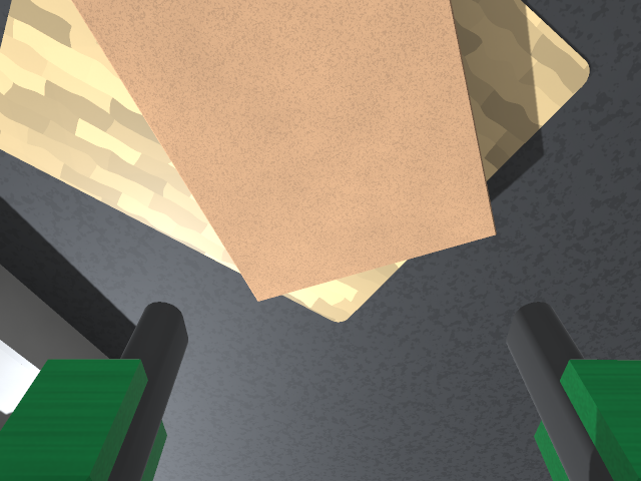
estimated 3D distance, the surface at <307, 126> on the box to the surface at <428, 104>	57 mm
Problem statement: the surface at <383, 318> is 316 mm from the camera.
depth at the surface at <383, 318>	316 mm
